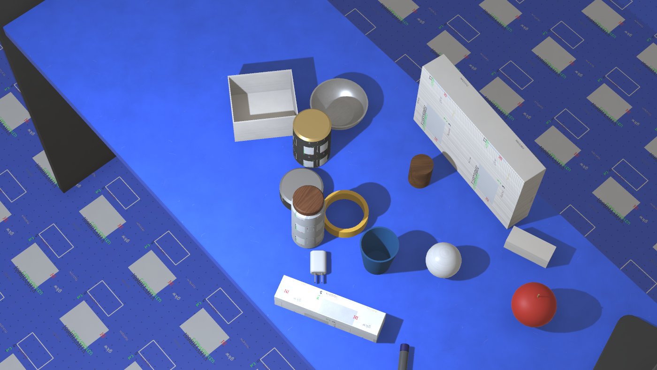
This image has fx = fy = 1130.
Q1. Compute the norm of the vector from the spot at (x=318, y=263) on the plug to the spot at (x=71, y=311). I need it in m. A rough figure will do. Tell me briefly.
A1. I'd say 1m.

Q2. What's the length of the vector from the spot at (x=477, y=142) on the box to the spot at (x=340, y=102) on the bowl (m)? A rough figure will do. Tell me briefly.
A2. Somewhere around 0.3m.

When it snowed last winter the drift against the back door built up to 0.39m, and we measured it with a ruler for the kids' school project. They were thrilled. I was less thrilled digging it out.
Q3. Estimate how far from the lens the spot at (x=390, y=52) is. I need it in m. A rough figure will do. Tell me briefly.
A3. Roughly 3.3m.

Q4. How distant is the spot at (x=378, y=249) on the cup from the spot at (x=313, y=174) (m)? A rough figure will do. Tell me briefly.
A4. Roughly 0.2m.

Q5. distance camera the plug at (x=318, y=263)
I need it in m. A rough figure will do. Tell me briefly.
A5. It's roughly 2.1m from the lens.

